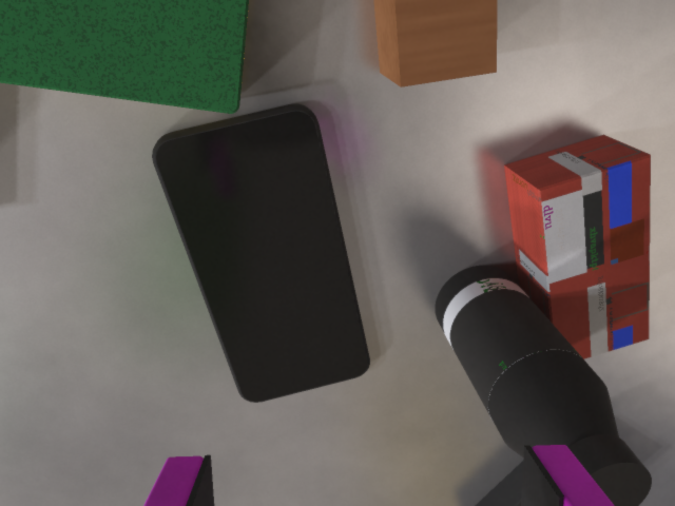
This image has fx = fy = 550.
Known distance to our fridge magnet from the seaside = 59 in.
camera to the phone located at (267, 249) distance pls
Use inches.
10.3 in
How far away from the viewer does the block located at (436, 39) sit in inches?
8 in
